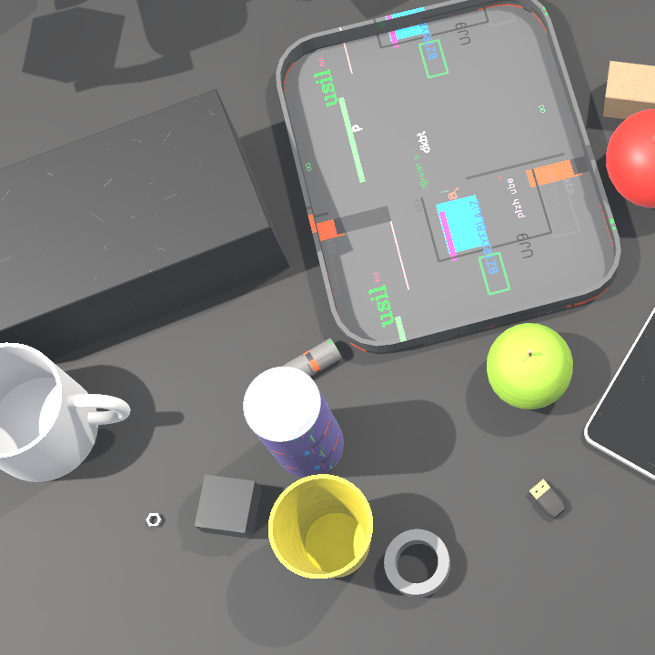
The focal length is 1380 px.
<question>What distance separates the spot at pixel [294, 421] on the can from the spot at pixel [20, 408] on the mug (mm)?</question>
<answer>Somewhere around 273 mm.</answer>
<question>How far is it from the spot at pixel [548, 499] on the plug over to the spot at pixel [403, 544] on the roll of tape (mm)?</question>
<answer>Straight line: 114 mm.</answer>
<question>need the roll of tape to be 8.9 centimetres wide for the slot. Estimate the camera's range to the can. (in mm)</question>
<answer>I'd say 933 mm.</answer>
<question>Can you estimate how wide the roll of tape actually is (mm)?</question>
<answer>It measures about 49 mm.</answer>
